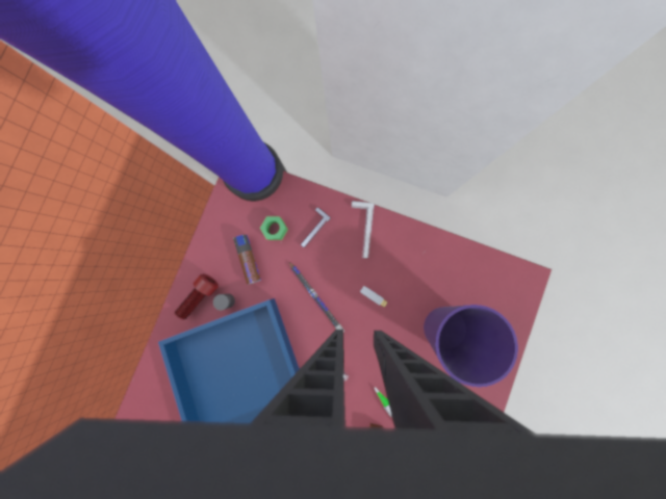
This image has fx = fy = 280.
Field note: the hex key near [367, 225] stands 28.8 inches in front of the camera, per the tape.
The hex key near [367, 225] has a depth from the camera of 28.8 inches.
